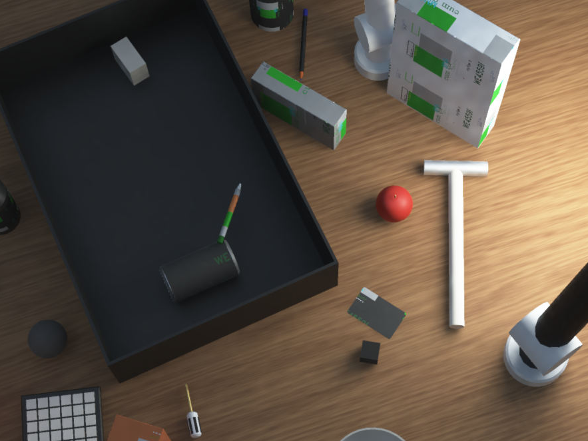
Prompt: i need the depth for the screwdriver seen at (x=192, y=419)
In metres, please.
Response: That's 1.99m.

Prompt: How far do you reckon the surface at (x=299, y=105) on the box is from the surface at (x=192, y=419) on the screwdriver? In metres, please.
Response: About 0.56m, straight-line.

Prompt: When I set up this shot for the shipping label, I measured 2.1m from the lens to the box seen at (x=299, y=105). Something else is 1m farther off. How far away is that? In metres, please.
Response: It works out to 3.1m.

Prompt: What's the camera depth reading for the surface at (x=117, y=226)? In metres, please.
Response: 2.13m from the camera.

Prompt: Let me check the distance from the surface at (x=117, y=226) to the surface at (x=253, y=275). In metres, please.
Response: Straight line: 0.25m.

